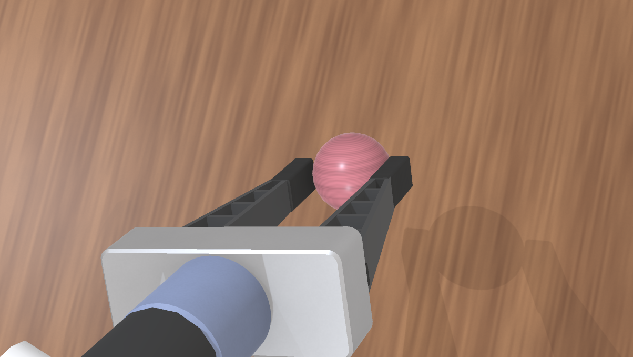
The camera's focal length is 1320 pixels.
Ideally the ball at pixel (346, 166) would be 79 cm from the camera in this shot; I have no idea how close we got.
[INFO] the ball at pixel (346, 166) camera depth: 59.6 cm
